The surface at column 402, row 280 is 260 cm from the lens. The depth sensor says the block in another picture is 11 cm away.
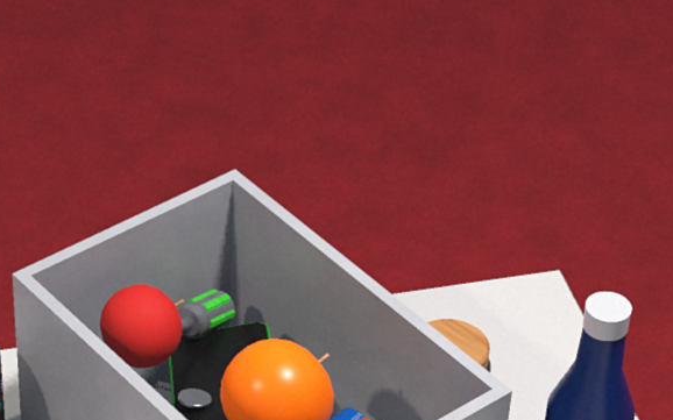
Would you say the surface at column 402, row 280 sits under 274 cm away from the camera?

yes

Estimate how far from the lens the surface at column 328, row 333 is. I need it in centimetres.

154

